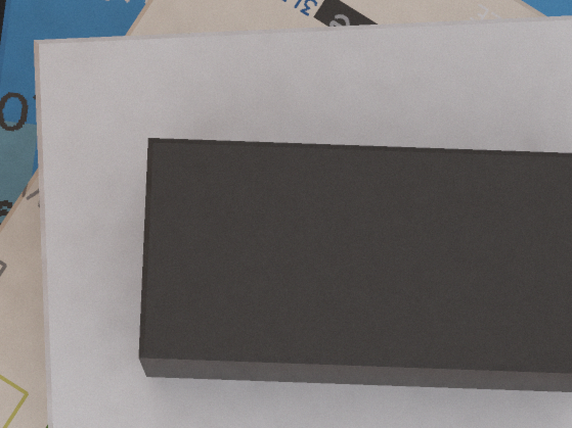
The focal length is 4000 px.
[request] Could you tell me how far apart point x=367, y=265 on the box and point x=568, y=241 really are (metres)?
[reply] 0.028 m
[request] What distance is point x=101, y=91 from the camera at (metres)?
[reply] 0.584 m
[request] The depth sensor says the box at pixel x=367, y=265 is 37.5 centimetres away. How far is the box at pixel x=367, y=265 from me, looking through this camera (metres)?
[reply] 0.375 m
